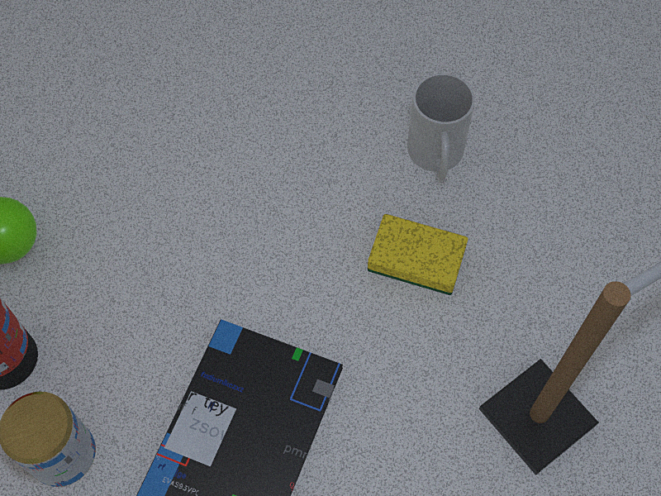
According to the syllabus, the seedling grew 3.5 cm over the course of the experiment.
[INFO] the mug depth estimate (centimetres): 113.7
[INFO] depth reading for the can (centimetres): 94.9
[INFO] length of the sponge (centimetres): 10.5
